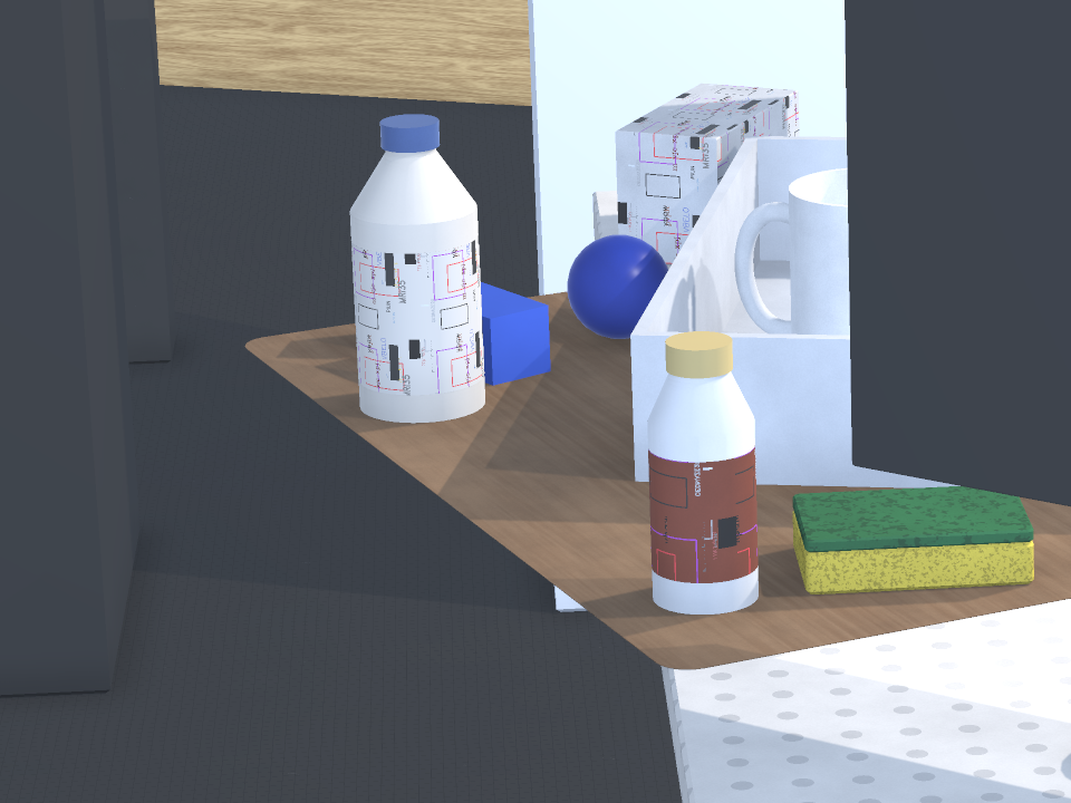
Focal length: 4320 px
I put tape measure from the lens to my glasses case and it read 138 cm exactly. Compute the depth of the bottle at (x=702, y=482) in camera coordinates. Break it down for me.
True size ≈ 4.7 cm
Endpoints: (649, 474), (755, 471)
Apparent size = √((755 - 649)² + (474 - 471)²) = 106 px
Distance from the camera = focal length · true size / apparent size = 4320 · 4.7 / 106 = 191.5 cm
